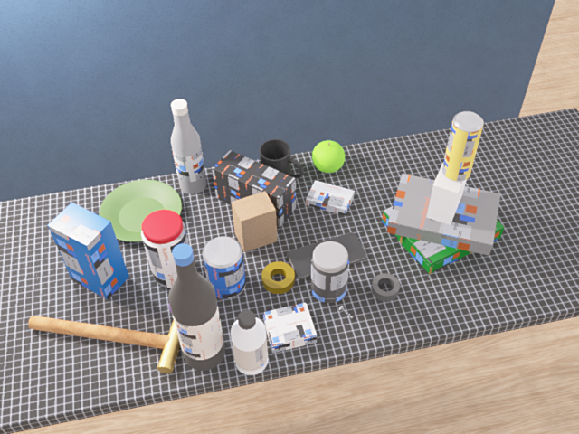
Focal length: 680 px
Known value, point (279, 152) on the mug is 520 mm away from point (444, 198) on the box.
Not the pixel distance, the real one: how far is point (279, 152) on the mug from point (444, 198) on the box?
520 mm.
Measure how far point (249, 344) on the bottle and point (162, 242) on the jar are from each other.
Around 319 mm.
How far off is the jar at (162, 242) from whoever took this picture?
Around 1568 mm.
